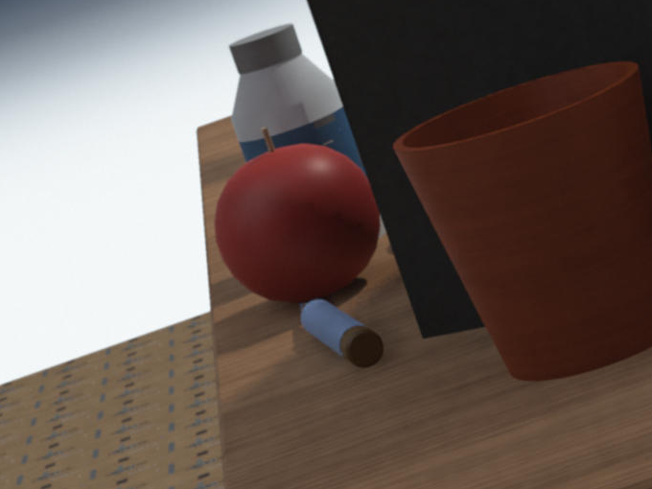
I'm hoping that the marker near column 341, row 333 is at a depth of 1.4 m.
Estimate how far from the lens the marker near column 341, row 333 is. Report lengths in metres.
I'd say 0.842 m.

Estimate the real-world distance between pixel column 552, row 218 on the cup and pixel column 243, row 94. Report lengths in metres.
About 0.348 m apart.

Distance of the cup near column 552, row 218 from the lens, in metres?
Around 0.717 m.

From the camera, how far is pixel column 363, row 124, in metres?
It's about 0.829 m away.

